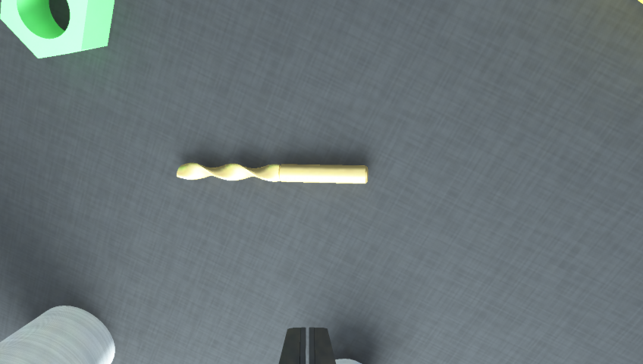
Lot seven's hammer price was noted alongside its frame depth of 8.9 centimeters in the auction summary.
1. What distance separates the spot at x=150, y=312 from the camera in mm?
282 millimetres
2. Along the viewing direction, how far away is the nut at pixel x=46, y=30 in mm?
217 millimetres
